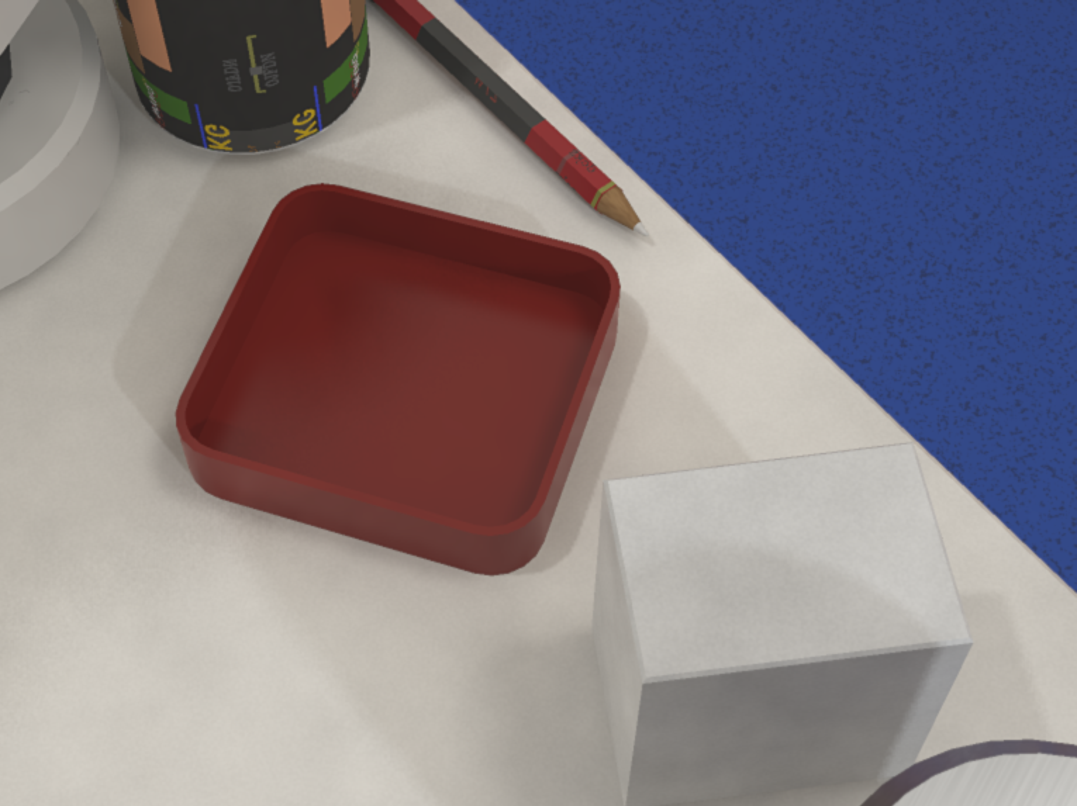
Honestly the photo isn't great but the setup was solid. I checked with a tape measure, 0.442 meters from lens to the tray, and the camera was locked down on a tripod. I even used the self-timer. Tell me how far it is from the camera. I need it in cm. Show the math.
Depth = 44.2 cm (from the question)
So the depth is 44.2 cm.
